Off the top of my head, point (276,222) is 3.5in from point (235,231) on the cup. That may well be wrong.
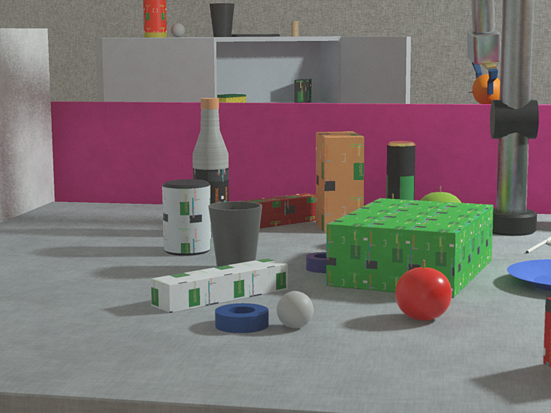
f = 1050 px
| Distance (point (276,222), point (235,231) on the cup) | 15.1in |
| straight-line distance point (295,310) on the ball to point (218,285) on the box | 6.4in |
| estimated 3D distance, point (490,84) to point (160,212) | 28in |
